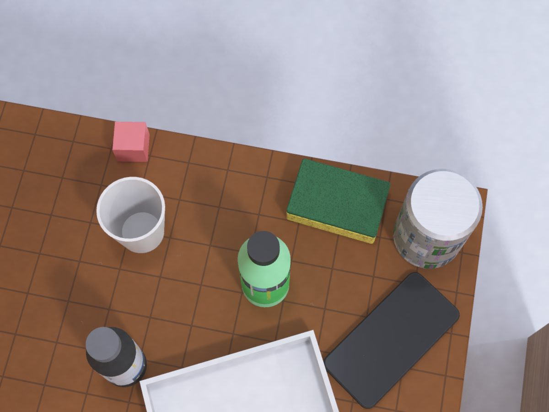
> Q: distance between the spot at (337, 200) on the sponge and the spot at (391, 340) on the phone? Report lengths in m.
0.157
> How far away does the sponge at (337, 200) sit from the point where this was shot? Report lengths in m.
0.929
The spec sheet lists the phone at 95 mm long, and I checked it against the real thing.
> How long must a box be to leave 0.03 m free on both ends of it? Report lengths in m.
0.155
